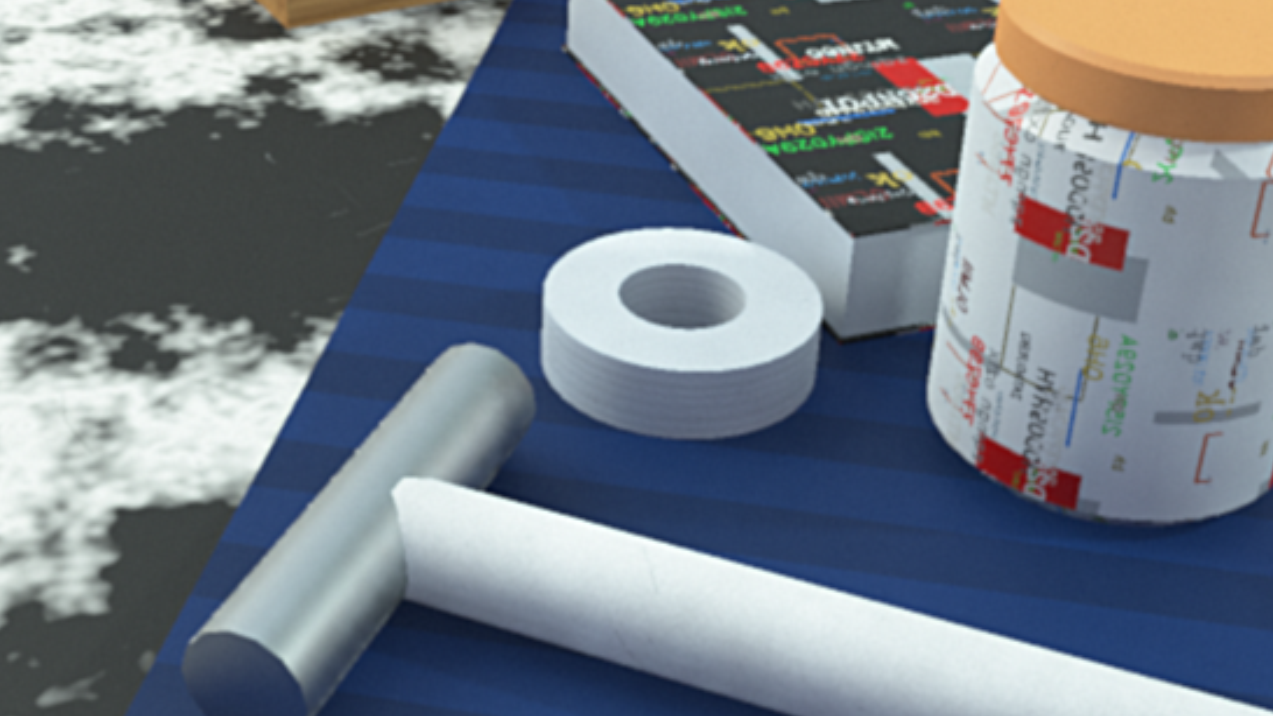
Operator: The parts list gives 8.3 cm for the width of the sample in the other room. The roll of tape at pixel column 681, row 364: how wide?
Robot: 6.5 cm
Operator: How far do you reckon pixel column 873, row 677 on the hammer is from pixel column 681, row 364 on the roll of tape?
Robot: 11.1 cm
